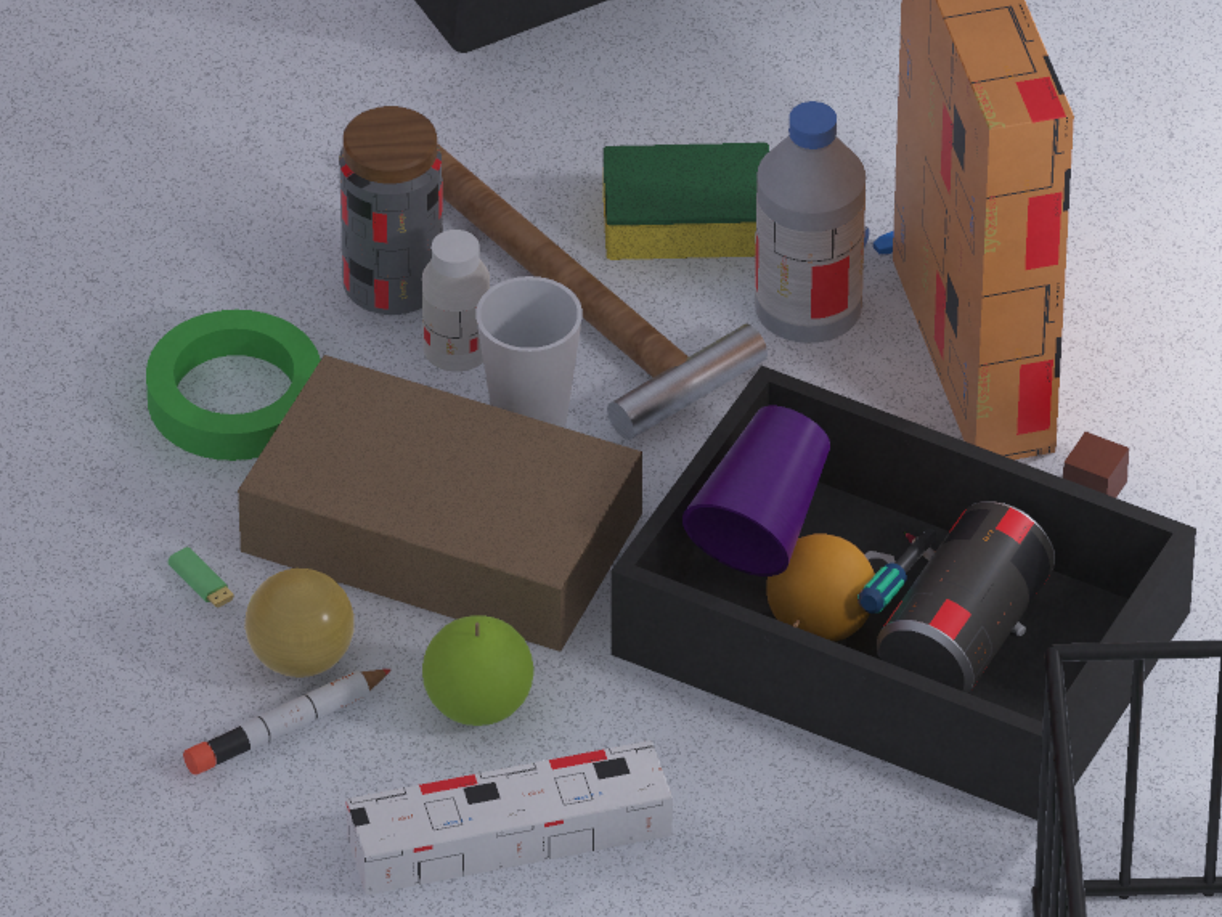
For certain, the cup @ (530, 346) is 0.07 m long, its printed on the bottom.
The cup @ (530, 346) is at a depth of 4.4 m.
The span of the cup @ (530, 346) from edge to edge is 0.05 m.
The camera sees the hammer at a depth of 4.44 m.
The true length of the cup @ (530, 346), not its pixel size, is 0.07 m.
